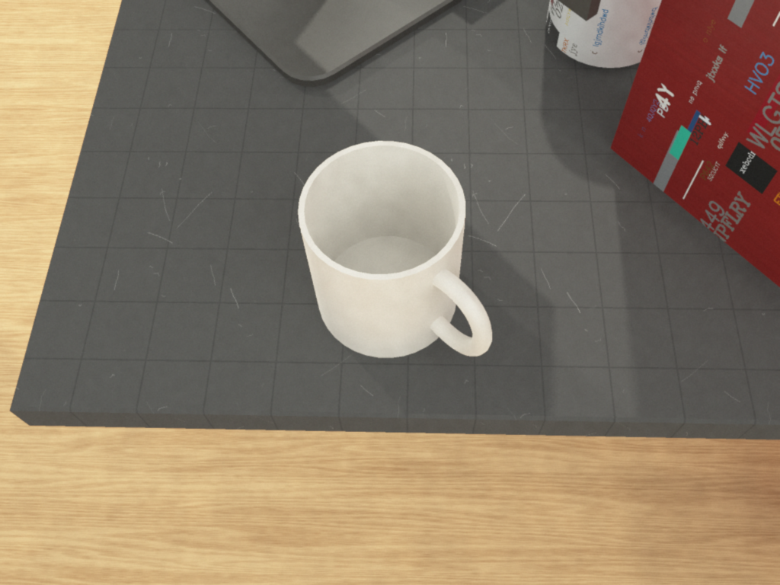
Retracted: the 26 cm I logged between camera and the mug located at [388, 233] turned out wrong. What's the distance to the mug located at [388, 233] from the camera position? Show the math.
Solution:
Actual size ≈ 12.1 cm
Edge pixels: (367, 142), (411, 353)
Apparent size = √((411 - 367)² + (353 - 142)²) = 216 px
Focal length ≈ 780 px
Distance = focal length × actual size / apparent size = 780 × 12.1 / 216 = 43.7 cm
